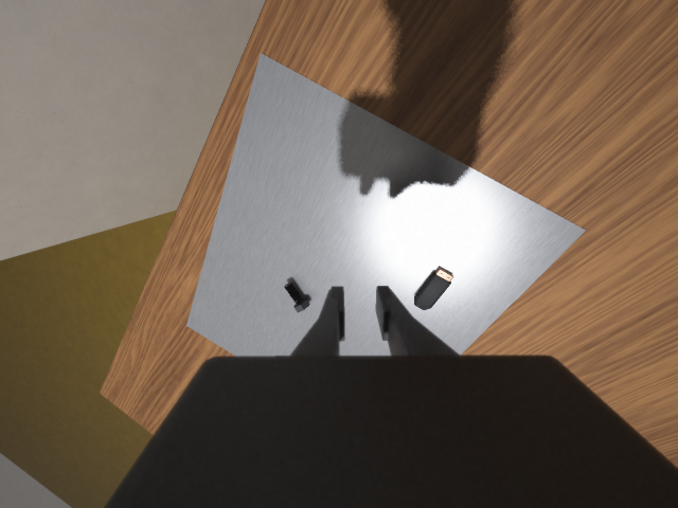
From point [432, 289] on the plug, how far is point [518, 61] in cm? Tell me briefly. ~17.7 centimetres
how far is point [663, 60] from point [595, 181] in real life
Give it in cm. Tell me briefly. Looks like 7.3 centimetres.
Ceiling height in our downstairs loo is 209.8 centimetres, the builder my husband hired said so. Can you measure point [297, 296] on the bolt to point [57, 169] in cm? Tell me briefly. roughly 59.8 centimetres
